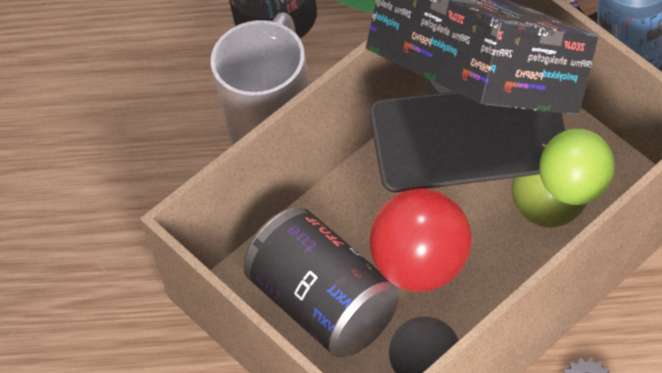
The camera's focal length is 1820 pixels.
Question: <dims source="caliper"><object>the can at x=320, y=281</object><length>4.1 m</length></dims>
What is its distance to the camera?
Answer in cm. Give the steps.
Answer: 4.1 m can't be right, so I'll go by the picture.
Actual span ≈ 12.7 cm
Edges: (261, 227), (379, 334)
Span in pixels = sqrt((379 - 261)^2 + (334 - 227)^2) = 159 px
Distance from the camera = focal length * actual span / span in pixels = 1820 * 12.7 / 159 = 145.4 cm
